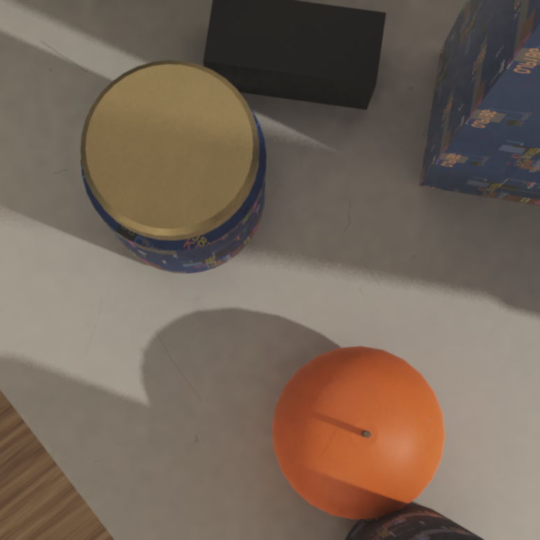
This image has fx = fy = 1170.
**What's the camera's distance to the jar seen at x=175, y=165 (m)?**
The camera is 0.386 meters from the jar seen at x=175, y=165.

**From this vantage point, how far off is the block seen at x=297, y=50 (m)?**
Around 0.45 meters.

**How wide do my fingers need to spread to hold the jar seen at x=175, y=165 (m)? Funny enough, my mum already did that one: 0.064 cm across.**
That 0.064 cm doesn't fit this picture. I'd estimate 0.064 meters.

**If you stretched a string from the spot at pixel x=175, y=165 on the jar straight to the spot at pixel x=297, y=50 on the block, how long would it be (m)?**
The distance is about 0.092 meters.

